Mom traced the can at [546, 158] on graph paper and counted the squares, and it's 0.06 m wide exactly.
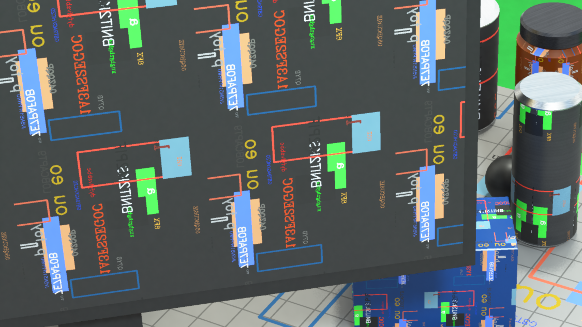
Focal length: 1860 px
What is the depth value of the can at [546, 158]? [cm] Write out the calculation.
True size ≈ 6.0 cm (your figure)
Edges: (511, 158), (580, 161)
Size in pixels = √((580 - 511)² + (161 - 158)²) = 69 px
Depth = focal length × true size / size in pixels = 1860 × 6.0 / 69 = 161.7 cm
